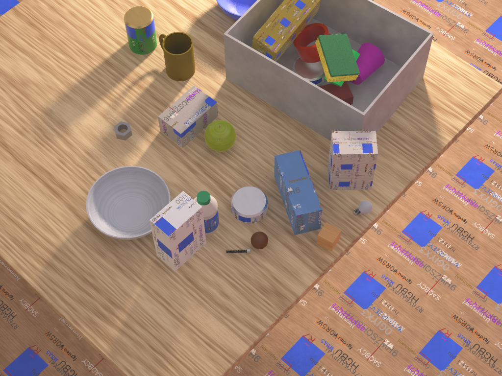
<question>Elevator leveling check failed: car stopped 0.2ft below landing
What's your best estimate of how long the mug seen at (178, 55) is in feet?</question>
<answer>0.4</answer>
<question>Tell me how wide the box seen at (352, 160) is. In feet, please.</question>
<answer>0.4</answer>
